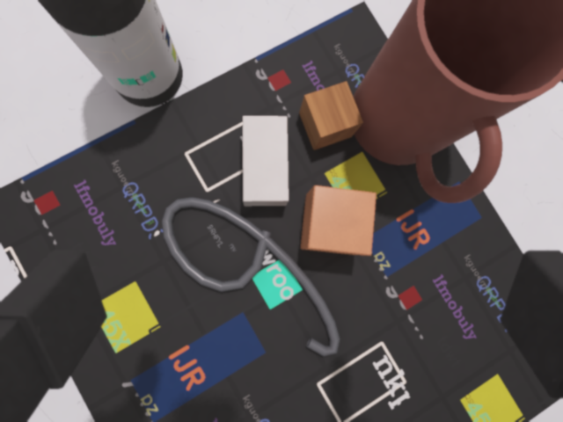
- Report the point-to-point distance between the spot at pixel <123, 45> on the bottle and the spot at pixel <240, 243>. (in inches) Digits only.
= 5.5
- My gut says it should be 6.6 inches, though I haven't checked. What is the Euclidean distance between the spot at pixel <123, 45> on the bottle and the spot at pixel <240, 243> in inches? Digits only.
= 5.5
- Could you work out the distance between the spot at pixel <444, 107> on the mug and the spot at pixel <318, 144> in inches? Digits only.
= 3.8
